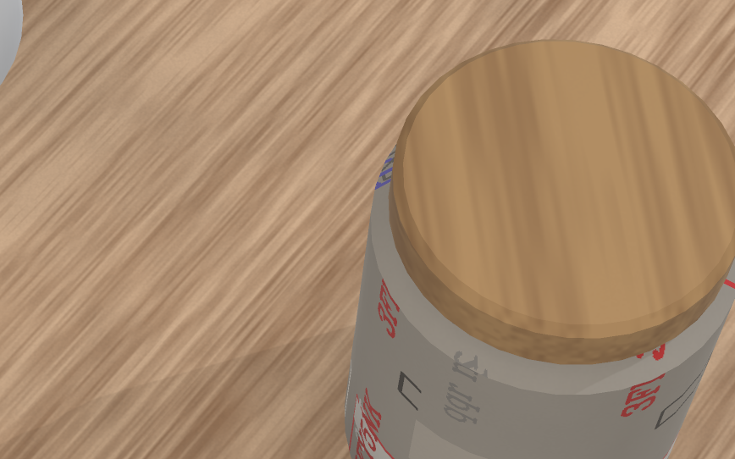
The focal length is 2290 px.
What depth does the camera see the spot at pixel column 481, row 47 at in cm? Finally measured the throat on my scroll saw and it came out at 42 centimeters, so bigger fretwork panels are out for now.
Roughly 63.2 centimeters
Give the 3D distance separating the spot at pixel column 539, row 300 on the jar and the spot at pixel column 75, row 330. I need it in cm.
Roughly 16.2 centimeters
